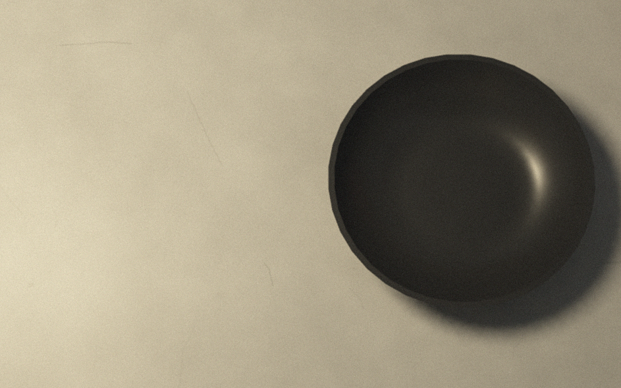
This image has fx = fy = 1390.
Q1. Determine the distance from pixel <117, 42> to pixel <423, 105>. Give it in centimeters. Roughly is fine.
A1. around 16 centimetres

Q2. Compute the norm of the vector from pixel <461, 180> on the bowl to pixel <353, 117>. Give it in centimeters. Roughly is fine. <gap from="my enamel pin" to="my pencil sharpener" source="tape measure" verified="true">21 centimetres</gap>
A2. around 6 centimetres

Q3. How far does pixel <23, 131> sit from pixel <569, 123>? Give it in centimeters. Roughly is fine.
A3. around 28 centimetres

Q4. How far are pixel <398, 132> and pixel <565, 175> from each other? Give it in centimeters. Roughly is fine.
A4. around 9 centimetres

